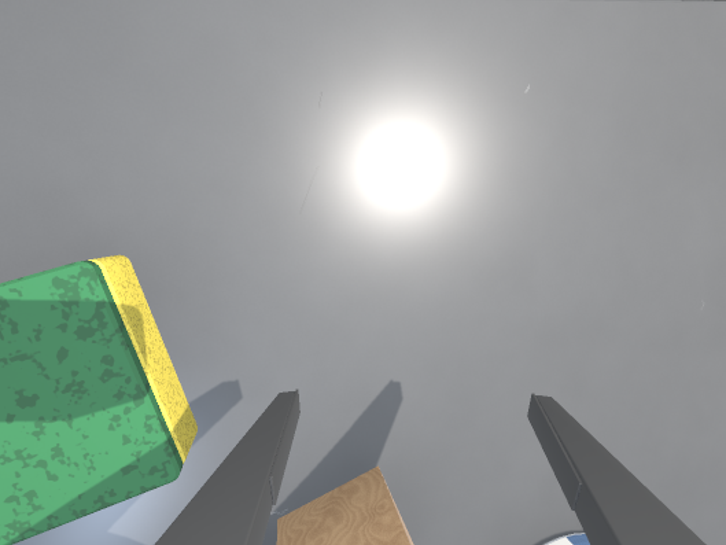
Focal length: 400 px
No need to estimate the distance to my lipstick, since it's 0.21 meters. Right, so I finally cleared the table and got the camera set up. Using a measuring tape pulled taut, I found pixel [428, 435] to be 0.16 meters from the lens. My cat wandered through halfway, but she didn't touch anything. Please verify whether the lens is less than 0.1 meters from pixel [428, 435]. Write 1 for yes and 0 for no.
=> 0
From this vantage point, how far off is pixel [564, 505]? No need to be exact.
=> 0.18 meters
